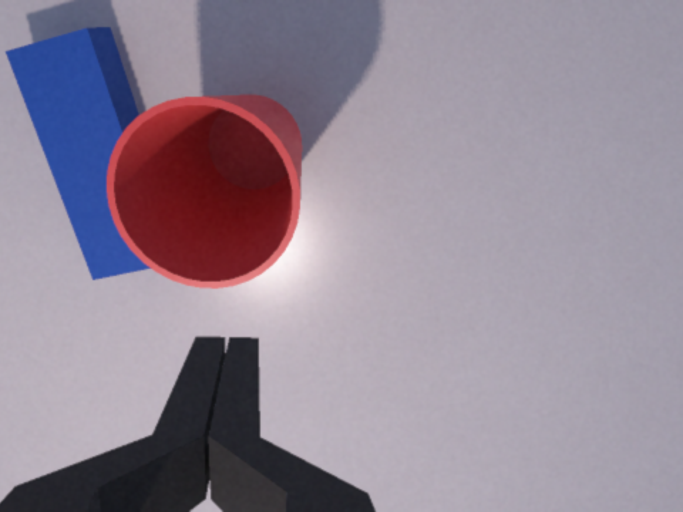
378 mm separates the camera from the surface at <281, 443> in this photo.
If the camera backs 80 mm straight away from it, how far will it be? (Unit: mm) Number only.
458

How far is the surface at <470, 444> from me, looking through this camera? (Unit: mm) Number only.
371

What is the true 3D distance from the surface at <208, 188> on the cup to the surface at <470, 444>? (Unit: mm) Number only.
206

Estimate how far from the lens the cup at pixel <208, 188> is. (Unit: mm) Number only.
301

